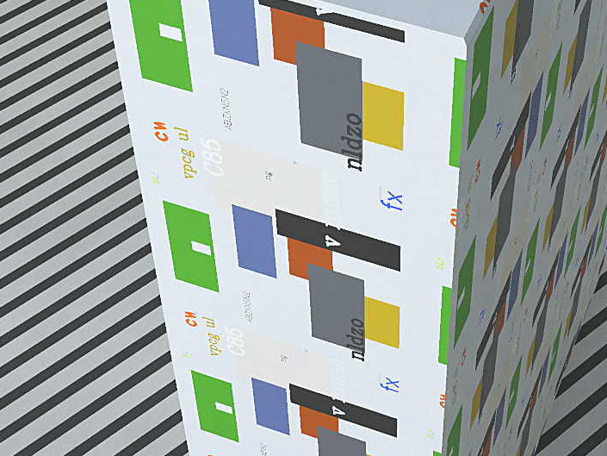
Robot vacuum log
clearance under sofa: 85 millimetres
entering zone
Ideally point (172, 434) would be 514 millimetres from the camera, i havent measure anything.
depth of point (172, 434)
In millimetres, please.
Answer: around 497 millimetres
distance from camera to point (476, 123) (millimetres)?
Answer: around 234 millimetres
